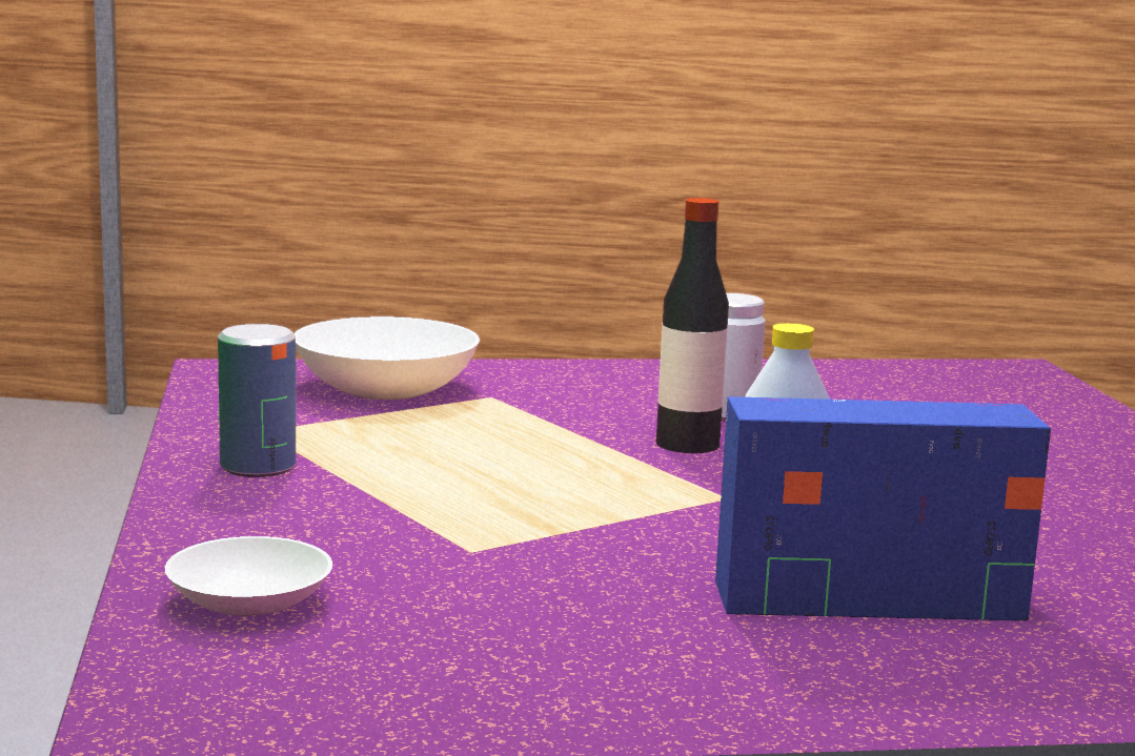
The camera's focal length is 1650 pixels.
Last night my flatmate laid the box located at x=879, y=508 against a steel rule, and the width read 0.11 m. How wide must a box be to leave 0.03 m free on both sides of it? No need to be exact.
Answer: 0.17 m
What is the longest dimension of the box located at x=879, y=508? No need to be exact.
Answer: 0.16 m
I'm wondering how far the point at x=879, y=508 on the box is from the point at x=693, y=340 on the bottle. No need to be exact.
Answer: 0.29 m
